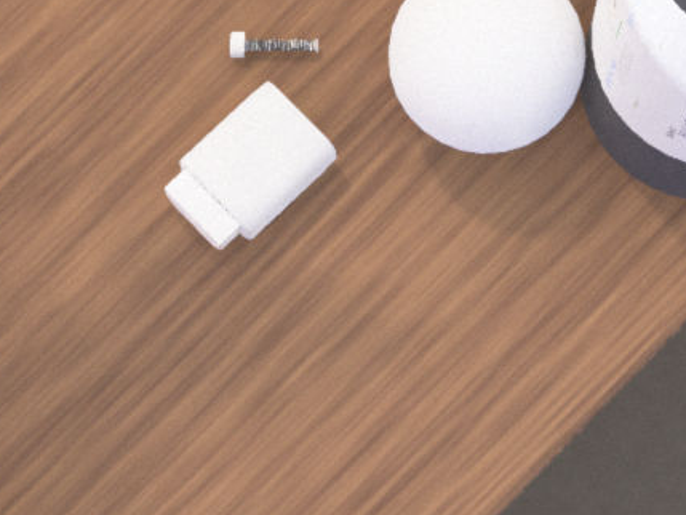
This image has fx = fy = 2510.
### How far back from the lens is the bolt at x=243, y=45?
about 75.2 centimetres

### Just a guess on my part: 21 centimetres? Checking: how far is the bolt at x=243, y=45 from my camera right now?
about 75.2 centimetres

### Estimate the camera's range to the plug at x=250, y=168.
about 73.1 centimetres

